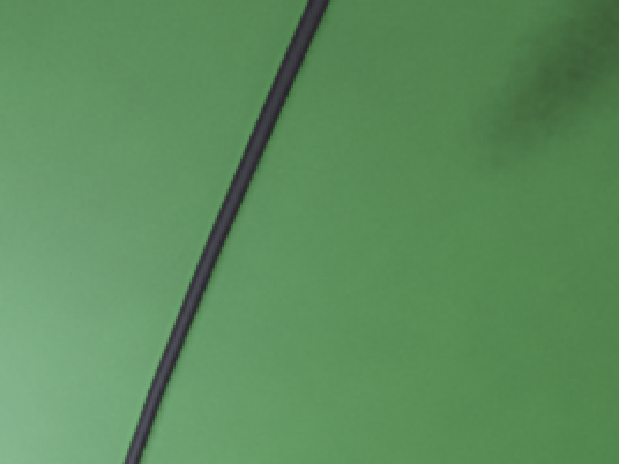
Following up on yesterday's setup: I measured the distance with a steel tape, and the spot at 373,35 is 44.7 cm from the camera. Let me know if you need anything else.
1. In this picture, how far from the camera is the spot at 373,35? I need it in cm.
Depth: 44.7 cm.
